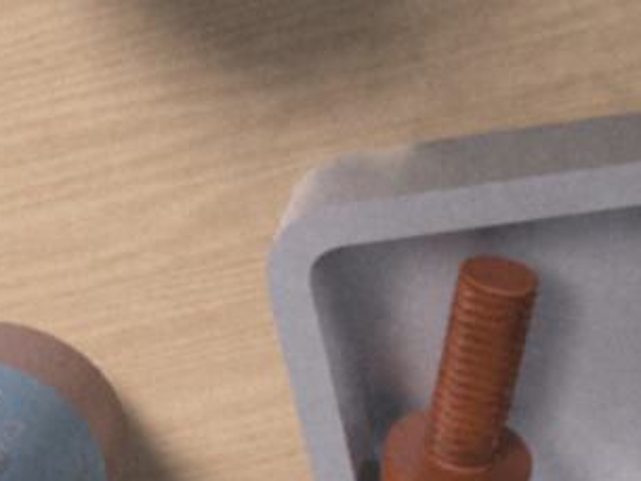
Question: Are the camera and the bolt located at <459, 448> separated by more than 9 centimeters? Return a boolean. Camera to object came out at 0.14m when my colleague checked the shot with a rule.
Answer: True

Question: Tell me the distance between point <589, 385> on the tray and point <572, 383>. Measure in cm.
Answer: 0.3 centimeters

